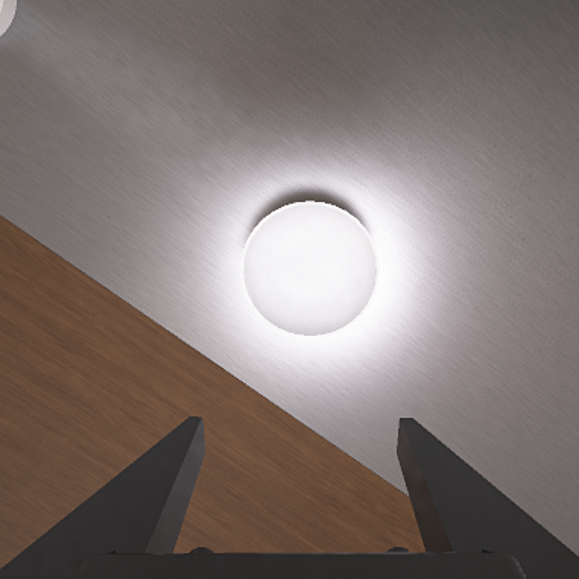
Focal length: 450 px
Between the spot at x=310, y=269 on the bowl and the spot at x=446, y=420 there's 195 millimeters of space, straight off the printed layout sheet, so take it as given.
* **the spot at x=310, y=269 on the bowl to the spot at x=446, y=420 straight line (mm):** 195
